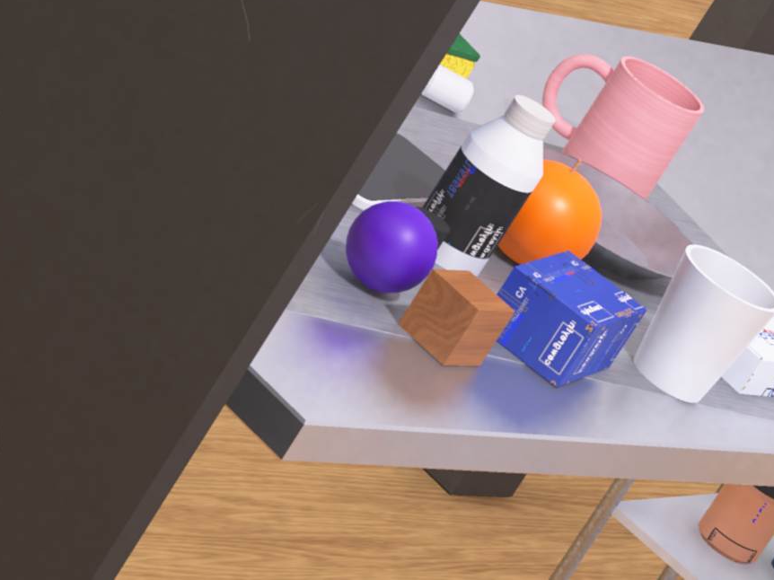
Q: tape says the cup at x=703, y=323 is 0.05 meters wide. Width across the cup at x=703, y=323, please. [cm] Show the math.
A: Real size ~ 5.0 cm (your figure)
So the width is 5.0 cm.
